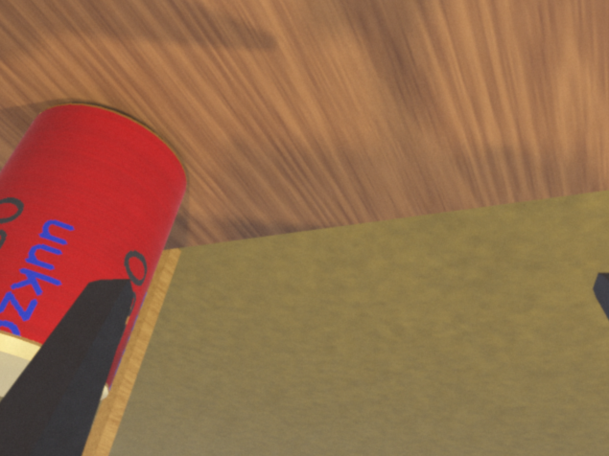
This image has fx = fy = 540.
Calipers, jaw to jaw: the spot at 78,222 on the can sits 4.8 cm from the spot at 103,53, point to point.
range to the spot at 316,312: 152.1 cm
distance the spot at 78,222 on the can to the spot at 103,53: 4.8 cm
